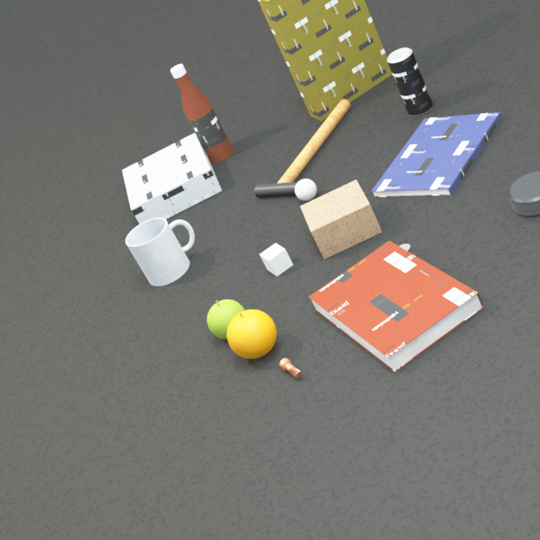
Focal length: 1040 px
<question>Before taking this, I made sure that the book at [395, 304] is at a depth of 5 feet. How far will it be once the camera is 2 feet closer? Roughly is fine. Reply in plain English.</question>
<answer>That comes to 3 feet.</answer>
